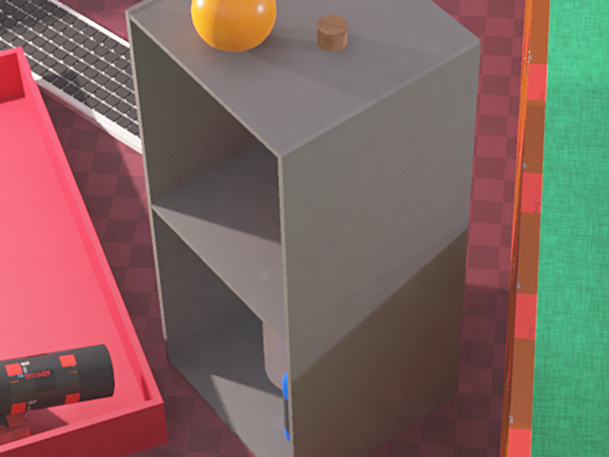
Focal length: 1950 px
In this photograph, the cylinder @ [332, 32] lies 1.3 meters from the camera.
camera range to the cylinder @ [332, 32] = 1.3 meters
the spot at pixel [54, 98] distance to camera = 1.84 meters
